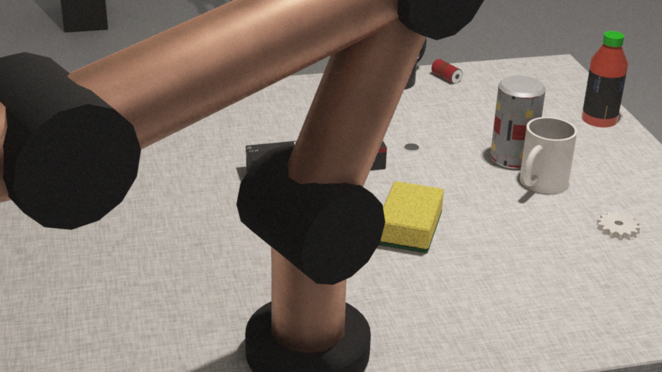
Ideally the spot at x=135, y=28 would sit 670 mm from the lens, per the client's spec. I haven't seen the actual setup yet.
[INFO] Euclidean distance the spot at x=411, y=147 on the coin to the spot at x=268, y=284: 396 mm
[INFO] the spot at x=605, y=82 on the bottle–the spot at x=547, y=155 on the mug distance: 235 mm
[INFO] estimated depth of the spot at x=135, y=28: 3637 mm
